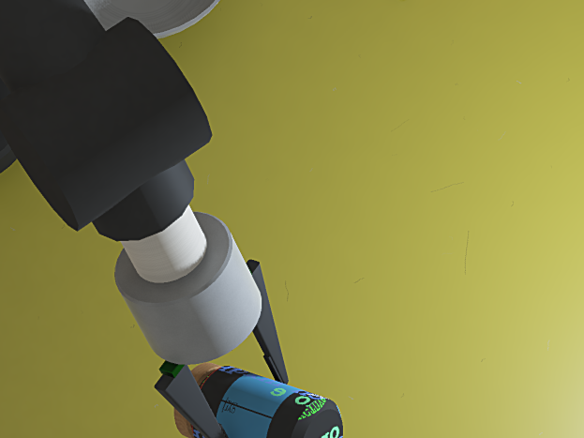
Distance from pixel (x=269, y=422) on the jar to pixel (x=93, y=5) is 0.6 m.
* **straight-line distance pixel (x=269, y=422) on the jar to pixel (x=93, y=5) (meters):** 0.6
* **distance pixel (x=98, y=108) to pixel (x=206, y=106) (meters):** 0.66
